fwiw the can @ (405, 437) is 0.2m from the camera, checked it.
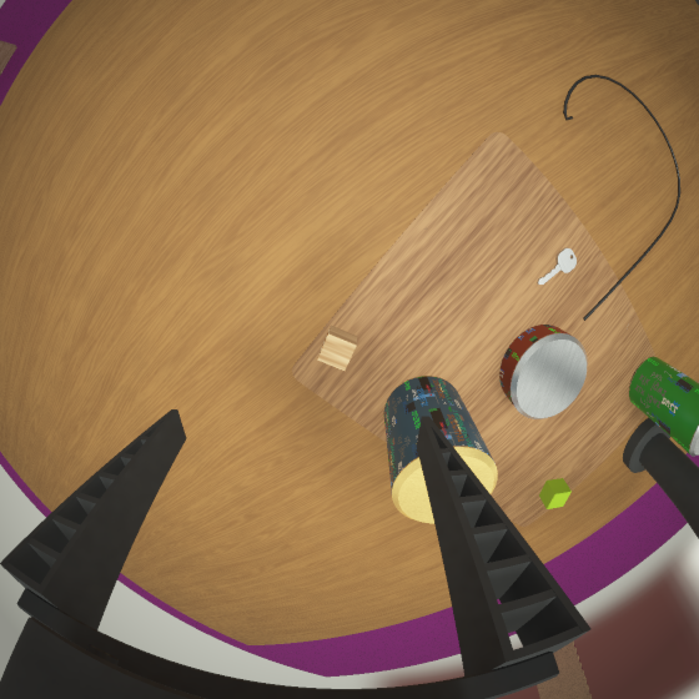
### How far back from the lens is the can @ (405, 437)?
0.2m.

